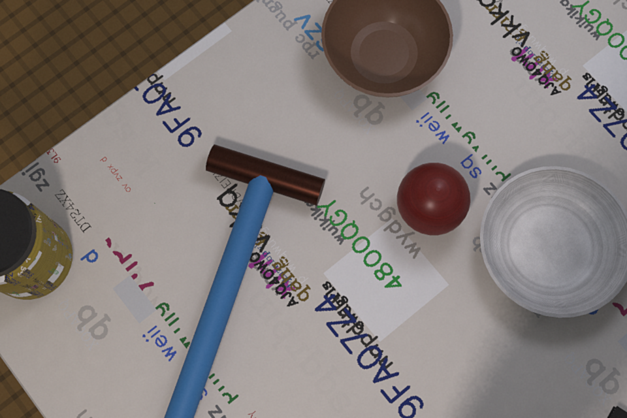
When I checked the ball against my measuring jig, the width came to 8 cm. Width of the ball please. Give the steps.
True size ≈ 8.0 cm (from the question)
No estimate is needed, so the answer is 8.0 cm.
